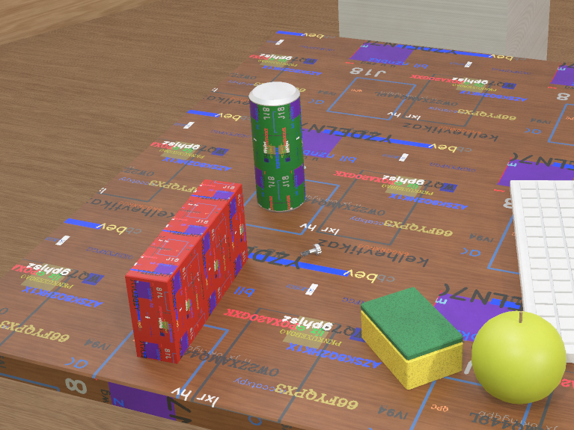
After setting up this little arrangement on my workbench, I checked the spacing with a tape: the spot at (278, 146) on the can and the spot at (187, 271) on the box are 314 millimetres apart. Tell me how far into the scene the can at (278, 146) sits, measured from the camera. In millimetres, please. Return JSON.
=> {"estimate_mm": 1629}
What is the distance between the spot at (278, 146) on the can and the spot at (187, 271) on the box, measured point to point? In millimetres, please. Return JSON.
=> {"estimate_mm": 314}
